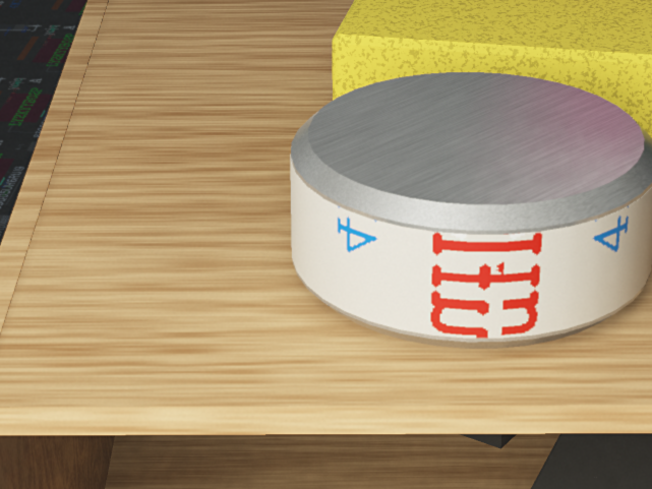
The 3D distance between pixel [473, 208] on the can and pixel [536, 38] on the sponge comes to 11 centimetres.
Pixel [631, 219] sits 39 centimetres from the camera.
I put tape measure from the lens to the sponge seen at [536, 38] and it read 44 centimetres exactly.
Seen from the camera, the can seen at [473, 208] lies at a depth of 35 centimetres.
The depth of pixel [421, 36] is 44 centimetres.
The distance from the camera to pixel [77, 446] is 48 centimetres.
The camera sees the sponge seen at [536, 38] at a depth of 44 centimetres.
